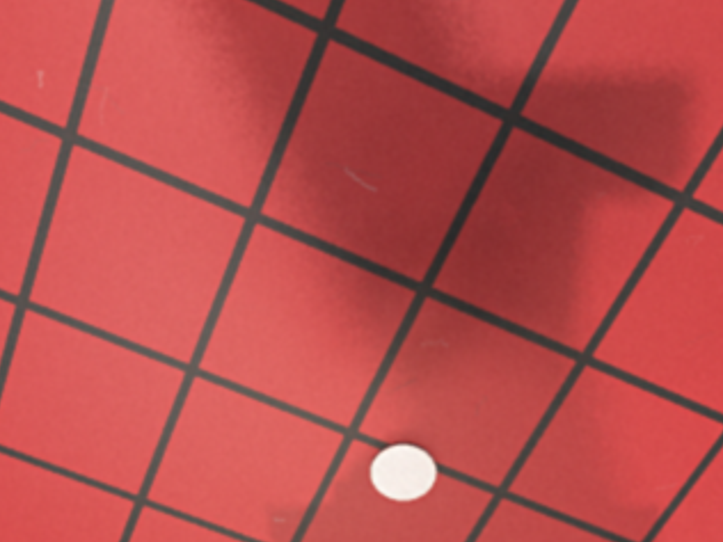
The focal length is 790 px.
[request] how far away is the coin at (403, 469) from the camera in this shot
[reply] Roughly 0.233m.
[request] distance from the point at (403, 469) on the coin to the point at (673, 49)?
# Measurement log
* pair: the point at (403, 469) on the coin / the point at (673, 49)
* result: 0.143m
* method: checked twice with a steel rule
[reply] 0.143m.
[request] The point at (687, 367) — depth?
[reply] Roughly 0.234m.
